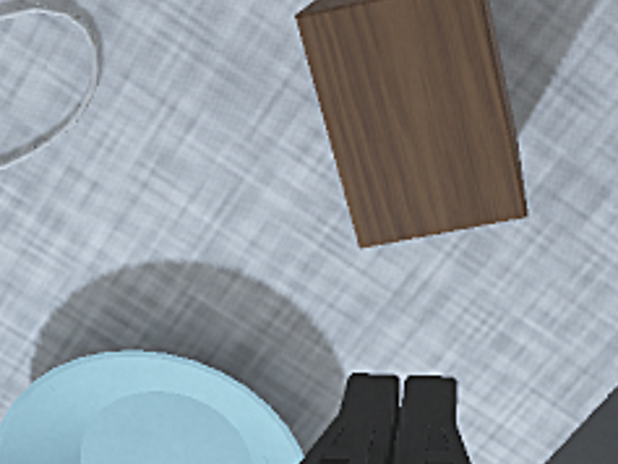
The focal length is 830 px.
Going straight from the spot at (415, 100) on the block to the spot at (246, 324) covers 7 inches.
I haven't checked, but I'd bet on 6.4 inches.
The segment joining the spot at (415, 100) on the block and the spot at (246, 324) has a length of 7 inches.
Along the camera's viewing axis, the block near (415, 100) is 9.8 inches out.
